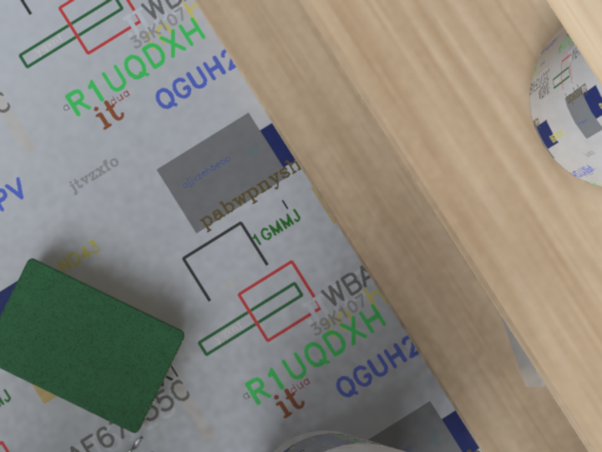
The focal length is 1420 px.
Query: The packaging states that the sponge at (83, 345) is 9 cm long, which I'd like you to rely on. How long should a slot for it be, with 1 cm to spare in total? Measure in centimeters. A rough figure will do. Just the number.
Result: 10
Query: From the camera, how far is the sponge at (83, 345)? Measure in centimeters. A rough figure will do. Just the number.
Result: 73
